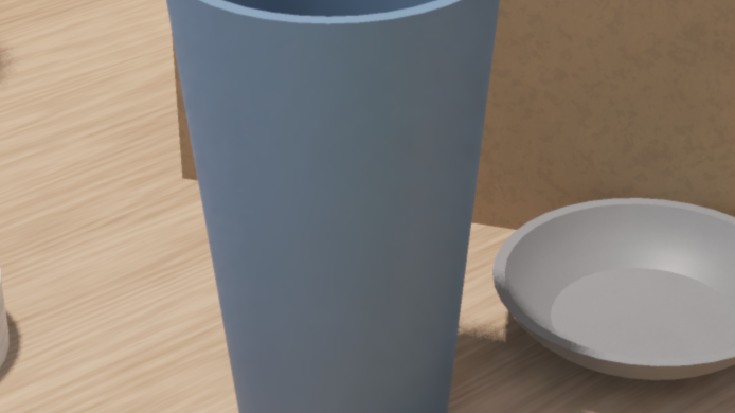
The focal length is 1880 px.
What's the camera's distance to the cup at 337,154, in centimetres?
36.6
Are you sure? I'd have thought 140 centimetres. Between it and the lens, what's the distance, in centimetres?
36.6
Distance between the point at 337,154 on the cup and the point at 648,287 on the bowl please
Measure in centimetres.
13.4
